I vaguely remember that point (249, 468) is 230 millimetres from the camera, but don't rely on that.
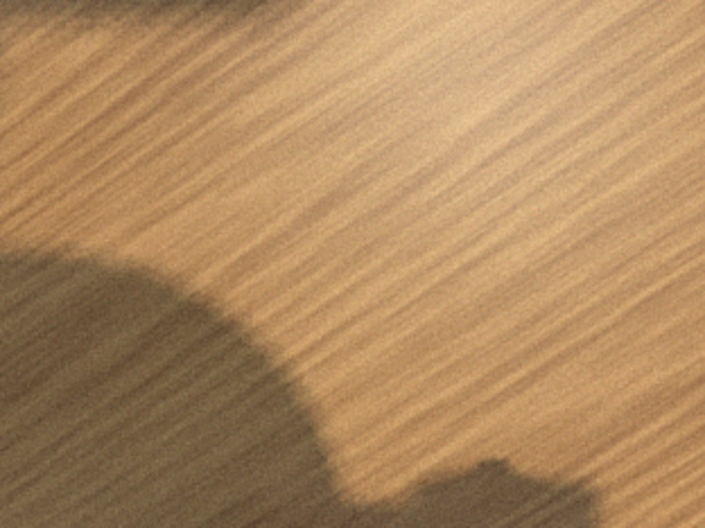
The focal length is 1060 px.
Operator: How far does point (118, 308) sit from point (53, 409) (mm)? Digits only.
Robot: 20
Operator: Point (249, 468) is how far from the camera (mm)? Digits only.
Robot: 174
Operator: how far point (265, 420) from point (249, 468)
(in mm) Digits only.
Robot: 9
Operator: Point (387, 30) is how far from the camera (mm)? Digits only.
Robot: 157
